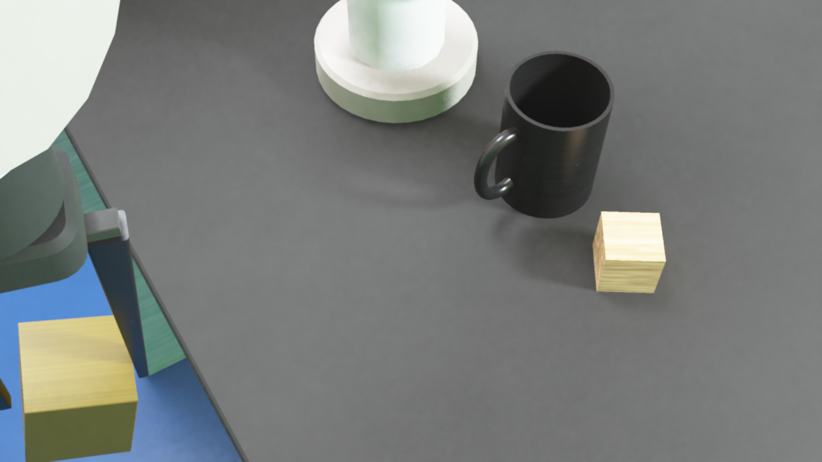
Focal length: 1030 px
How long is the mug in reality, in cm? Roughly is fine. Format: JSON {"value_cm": 13}
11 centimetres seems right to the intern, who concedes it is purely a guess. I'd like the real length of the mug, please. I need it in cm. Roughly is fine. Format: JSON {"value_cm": 13}
